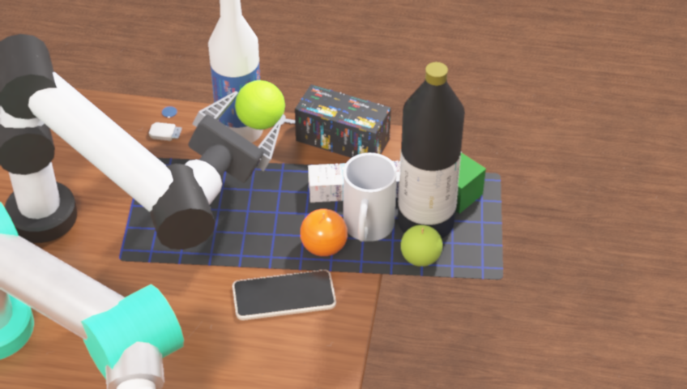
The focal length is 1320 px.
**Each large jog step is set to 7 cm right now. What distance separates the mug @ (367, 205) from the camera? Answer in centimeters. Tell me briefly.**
193 cm or so.

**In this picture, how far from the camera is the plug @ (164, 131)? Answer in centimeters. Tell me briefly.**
Maybe 215 cm.

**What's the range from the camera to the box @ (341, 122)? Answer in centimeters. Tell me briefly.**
Maybe 208 cm.

